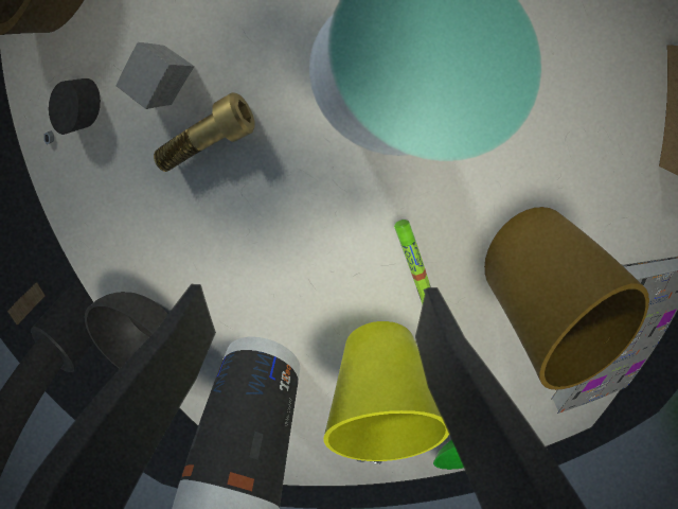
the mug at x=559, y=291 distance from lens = 11.6 centimeters
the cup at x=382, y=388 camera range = 15.9 centimeters
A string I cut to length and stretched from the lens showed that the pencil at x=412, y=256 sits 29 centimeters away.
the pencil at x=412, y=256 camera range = 29 centimeters
